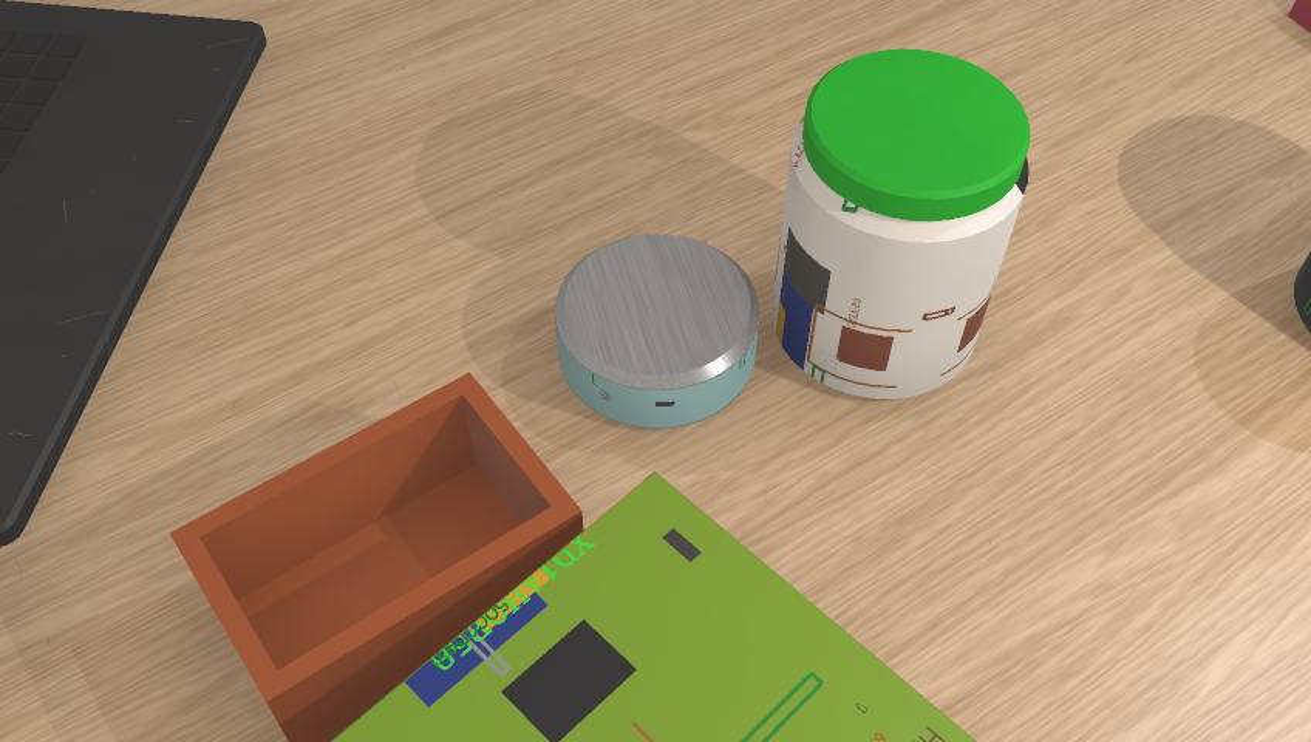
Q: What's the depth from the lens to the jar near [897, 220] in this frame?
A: 45.6 cm
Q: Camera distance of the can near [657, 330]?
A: 51.4 cm
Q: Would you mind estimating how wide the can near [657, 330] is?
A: 8.1 cm
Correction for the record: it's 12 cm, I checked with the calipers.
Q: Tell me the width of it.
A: 12 cm
